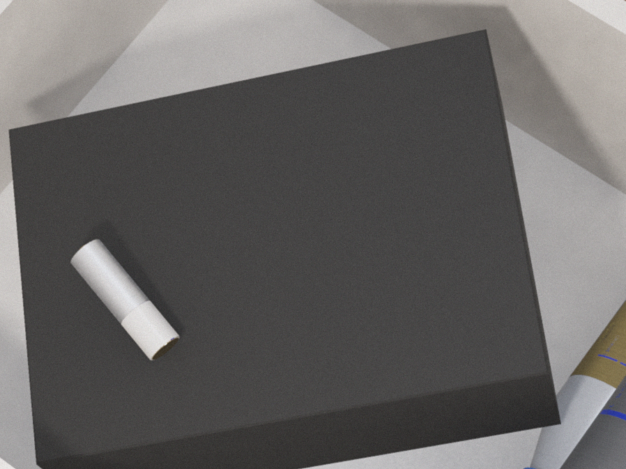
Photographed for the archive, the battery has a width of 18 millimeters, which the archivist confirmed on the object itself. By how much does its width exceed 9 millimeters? 9 millimeters
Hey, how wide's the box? 253 millimeters
